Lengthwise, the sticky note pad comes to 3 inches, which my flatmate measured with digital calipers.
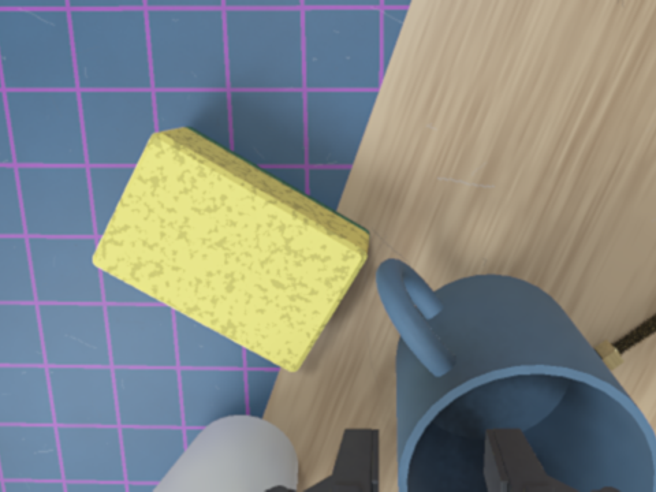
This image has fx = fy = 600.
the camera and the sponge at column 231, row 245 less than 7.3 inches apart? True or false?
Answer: false
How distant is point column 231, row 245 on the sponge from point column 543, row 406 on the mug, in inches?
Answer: 6.6
